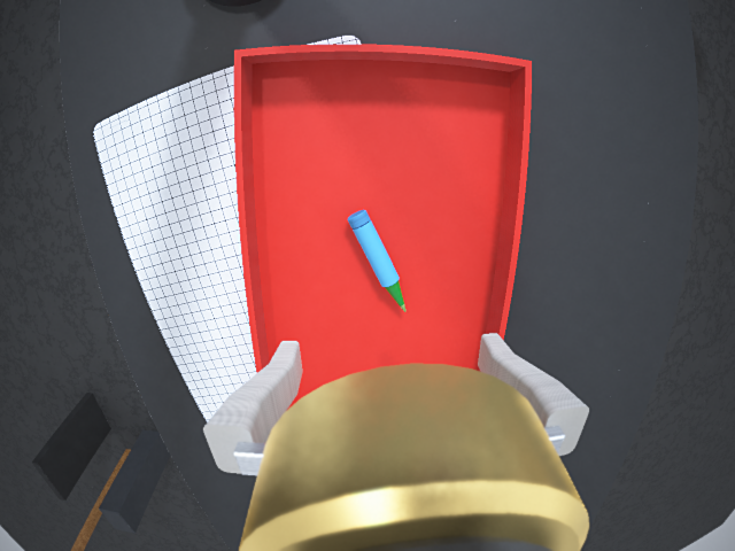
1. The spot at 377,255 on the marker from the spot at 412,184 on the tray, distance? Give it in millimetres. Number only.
60
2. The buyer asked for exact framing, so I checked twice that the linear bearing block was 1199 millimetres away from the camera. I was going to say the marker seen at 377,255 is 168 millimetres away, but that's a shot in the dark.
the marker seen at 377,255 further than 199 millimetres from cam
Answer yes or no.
Yes.
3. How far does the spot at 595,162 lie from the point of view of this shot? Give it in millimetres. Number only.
279
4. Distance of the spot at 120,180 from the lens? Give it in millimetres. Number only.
269
